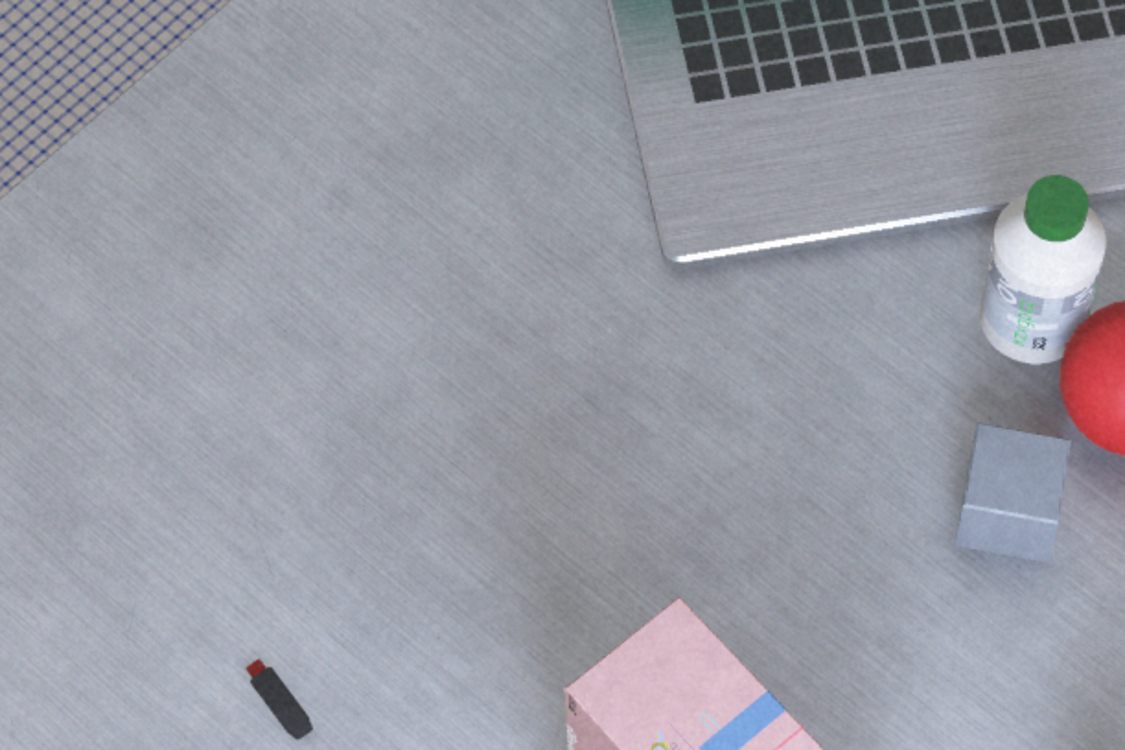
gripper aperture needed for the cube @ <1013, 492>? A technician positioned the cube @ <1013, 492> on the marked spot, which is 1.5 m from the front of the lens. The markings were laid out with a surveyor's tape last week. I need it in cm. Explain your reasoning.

Depth ~ 150.0 cm (your figure)
Endpoints: (965, 484), (1061, 501)
Apparent size = sqrt((1061 - 965)**2 + (501 - 484)**2) = 97 px
Focal length ~ 3170 px
Real size = depth * apparent size / focal length = 150.0 * 97 / 3170 = 4.6 cm
